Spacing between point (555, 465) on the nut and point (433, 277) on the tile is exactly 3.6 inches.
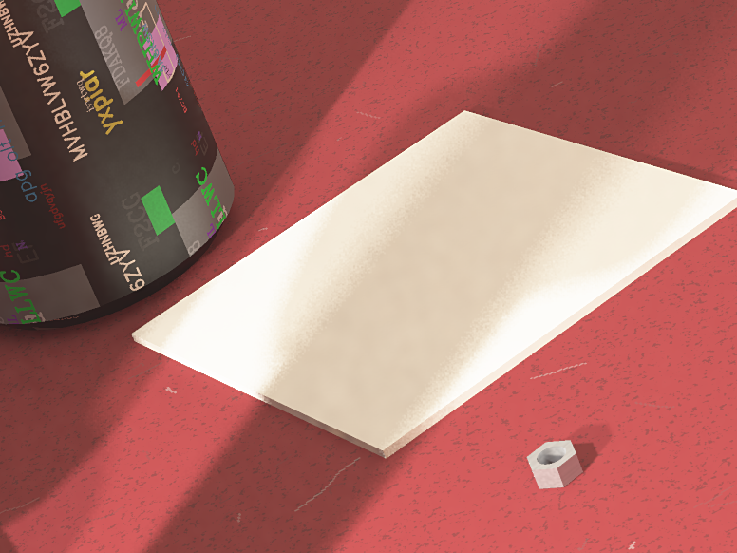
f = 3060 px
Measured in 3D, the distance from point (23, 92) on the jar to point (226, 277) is 2.4 inches.
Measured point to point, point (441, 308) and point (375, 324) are 0.6 inches apart.
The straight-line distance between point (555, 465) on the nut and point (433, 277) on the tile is 3.6 inches.
